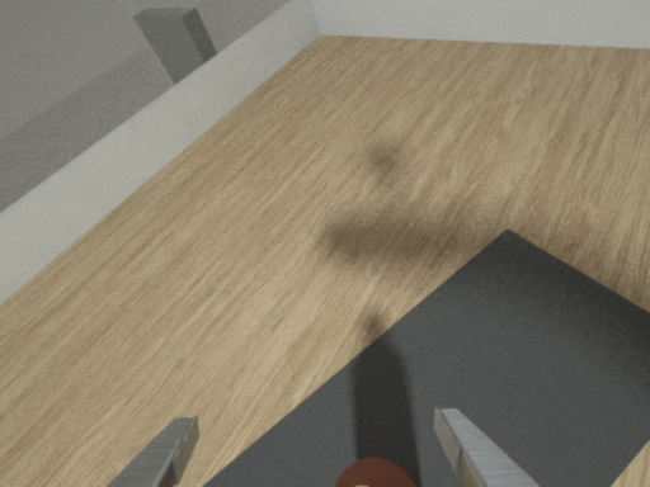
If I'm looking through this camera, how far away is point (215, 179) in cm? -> 75.3
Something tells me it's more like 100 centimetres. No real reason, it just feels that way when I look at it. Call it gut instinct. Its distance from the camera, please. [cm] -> 75.3
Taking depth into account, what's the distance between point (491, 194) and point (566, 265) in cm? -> 15.8
